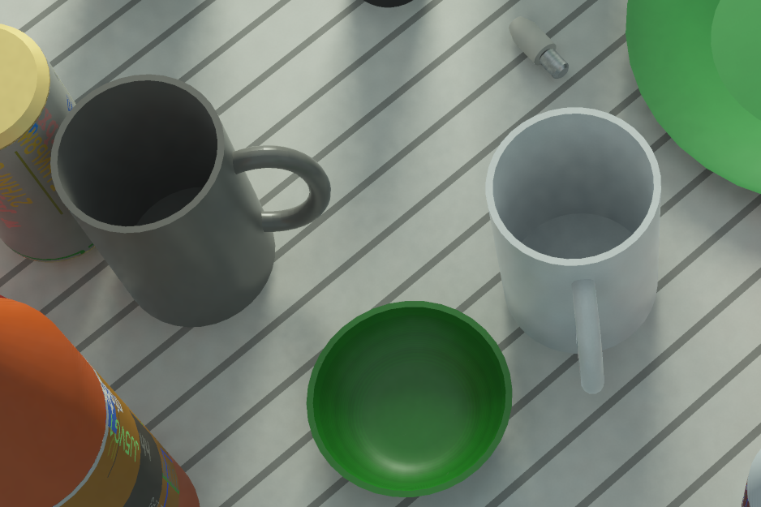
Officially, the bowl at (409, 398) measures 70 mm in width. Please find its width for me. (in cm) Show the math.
Physical span = 7.0 cm (as stated)
So the width is 7.0 cm.
